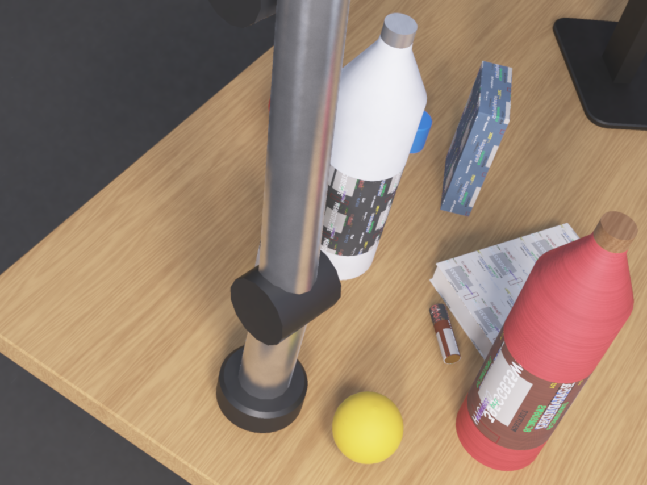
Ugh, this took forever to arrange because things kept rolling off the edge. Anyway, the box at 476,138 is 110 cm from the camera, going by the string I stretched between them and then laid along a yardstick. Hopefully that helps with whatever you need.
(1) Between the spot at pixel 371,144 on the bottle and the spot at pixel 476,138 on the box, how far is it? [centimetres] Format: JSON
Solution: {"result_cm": 18.9}
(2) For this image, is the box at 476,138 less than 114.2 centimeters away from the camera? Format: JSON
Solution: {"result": true}
